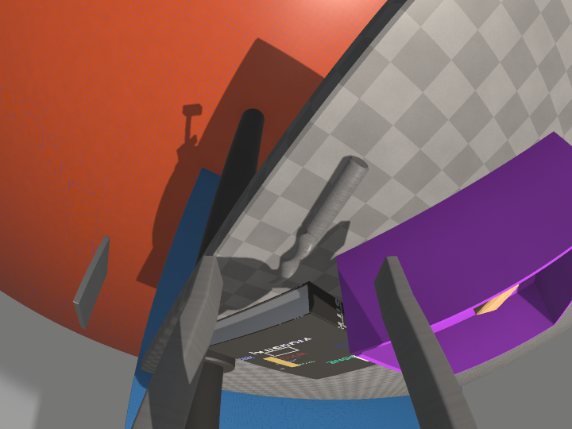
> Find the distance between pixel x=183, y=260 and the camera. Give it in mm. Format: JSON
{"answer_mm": 777}
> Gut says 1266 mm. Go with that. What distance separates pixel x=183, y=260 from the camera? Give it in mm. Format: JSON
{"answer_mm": 777}
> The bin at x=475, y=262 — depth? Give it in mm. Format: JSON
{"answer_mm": 117}
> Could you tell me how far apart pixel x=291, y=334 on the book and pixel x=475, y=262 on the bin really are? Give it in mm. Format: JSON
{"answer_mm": 161}
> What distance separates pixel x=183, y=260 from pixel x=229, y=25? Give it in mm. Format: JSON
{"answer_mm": 781}
